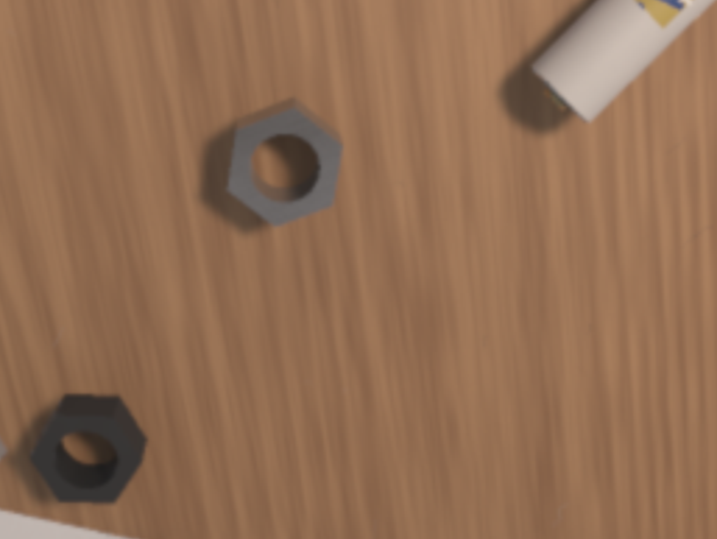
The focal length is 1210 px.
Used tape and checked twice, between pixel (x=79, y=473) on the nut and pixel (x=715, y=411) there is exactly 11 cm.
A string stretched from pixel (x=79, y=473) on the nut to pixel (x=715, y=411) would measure 11 cm.
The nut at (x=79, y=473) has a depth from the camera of 20.4 cm.
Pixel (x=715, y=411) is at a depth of 21.2 cm.
